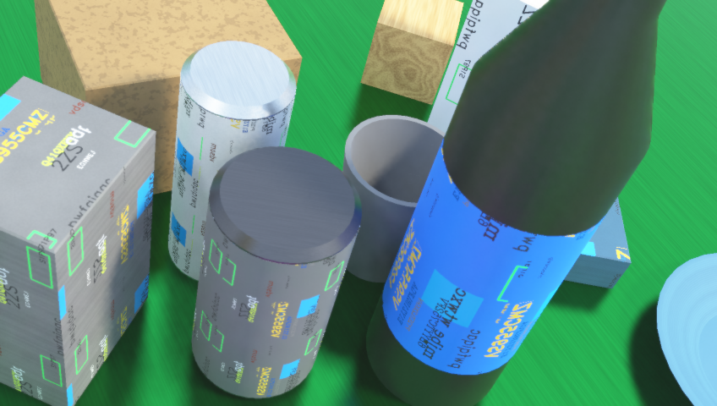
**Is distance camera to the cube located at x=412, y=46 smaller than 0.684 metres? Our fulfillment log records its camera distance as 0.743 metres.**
no

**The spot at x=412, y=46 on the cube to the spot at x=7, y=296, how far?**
0.421 metres

